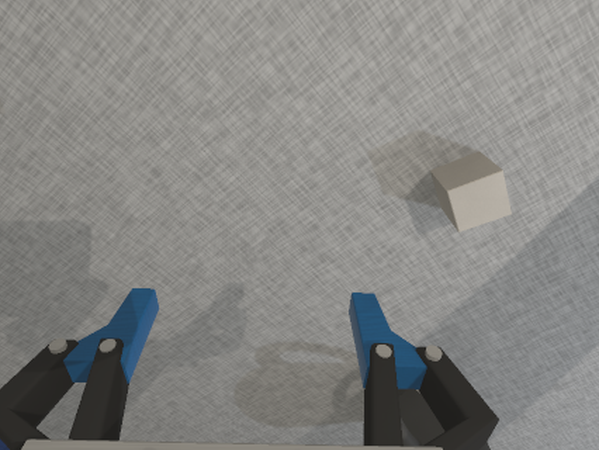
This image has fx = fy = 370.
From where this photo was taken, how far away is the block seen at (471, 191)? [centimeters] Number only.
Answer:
20.2
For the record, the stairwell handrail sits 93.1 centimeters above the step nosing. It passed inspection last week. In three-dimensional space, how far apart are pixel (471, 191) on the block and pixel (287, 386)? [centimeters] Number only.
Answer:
23.3
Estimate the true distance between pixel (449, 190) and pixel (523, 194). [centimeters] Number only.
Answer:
6.9
